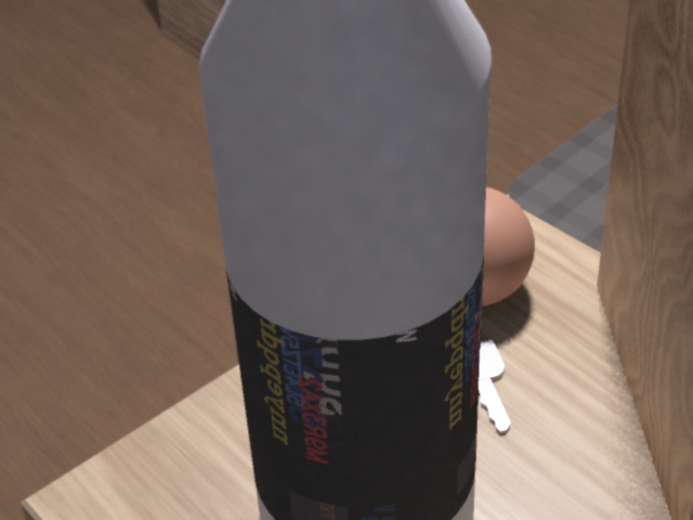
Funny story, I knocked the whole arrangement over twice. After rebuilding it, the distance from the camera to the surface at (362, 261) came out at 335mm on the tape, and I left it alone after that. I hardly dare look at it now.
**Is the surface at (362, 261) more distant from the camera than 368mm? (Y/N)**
N

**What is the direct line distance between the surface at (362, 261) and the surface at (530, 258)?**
around 196mm

